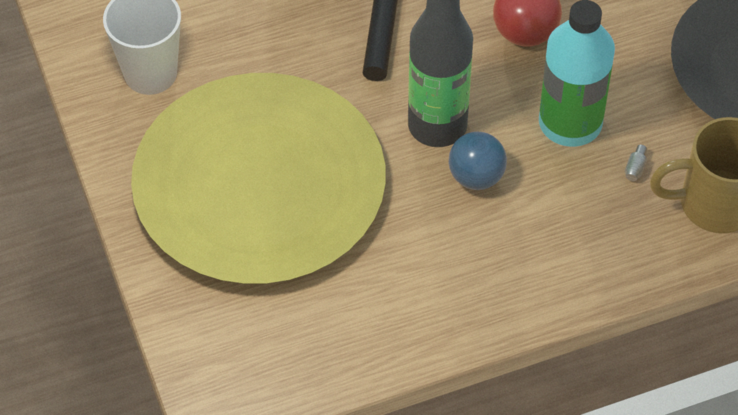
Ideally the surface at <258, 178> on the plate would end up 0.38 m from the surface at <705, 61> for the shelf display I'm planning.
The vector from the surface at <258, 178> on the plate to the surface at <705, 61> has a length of 0.47 m.
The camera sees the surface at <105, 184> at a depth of 1.97 m.
